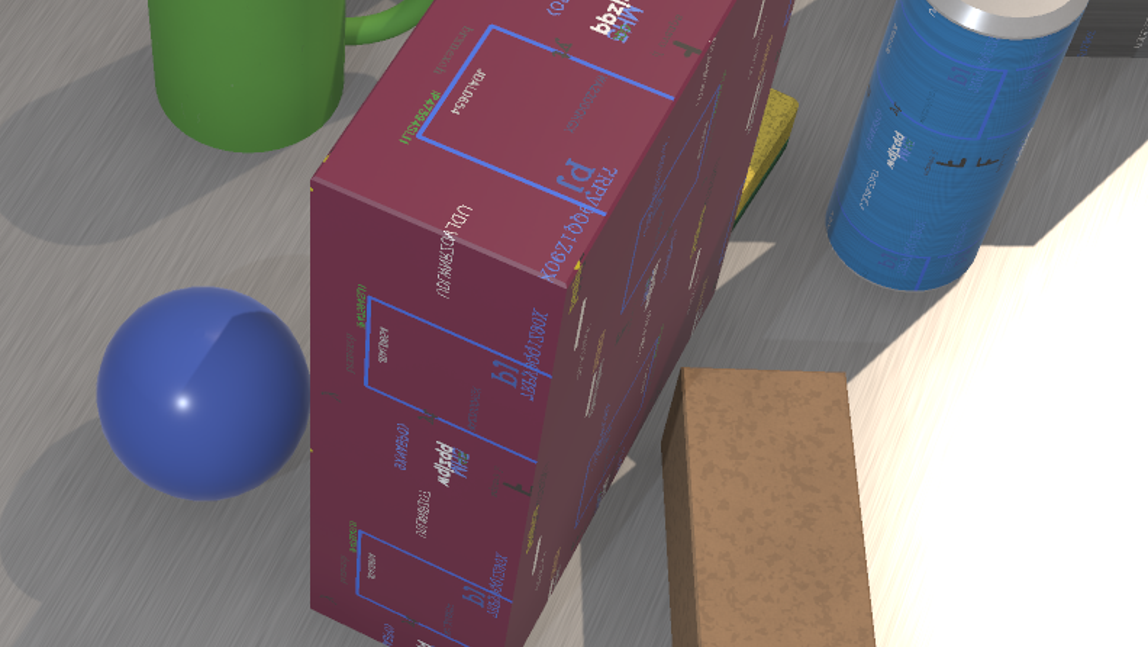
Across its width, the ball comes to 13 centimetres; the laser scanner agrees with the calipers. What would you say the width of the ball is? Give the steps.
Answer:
Physical size: about 13.0 cm (as stated)
There's nothing to calculate: the width is 13.0 cm.
